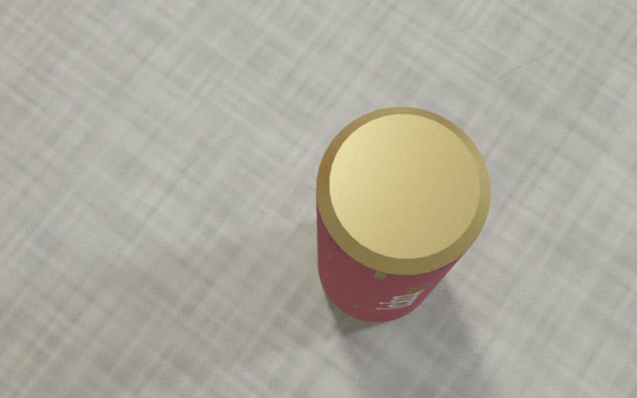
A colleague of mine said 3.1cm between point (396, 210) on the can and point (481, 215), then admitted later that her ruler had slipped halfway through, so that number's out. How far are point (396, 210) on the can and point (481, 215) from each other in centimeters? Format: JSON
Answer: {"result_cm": 2.6}
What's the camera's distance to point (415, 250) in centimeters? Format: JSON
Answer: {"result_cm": 24.1}
